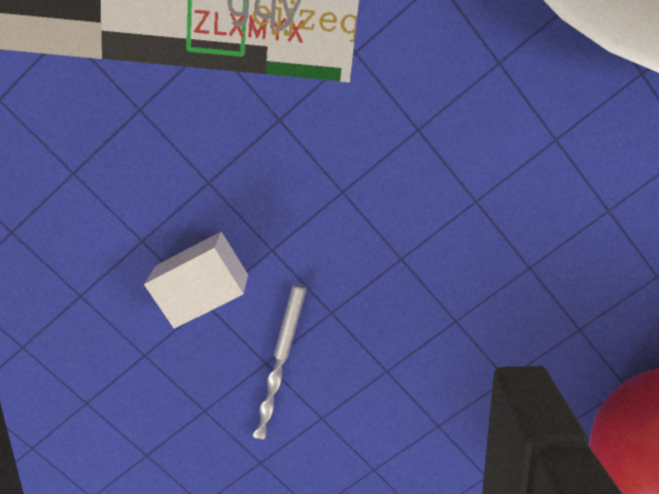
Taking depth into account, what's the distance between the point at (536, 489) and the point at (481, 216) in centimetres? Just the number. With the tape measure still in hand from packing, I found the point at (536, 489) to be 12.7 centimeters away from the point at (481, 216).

12.7

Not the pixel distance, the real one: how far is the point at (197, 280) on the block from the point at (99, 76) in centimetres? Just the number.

6.1

